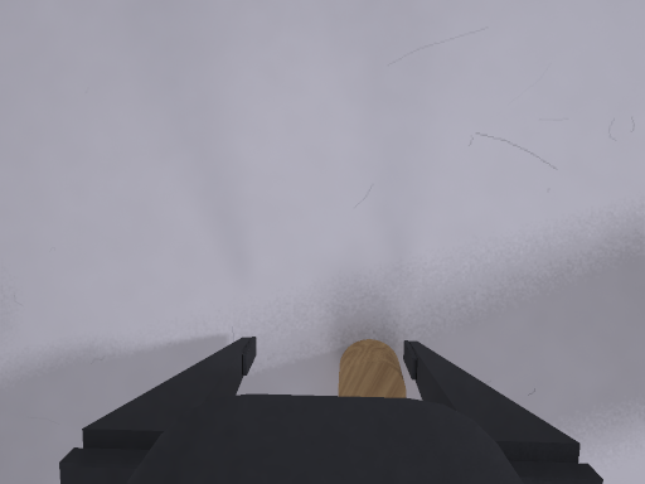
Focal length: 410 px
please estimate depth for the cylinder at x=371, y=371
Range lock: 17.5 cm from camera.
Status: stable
17.5 cm
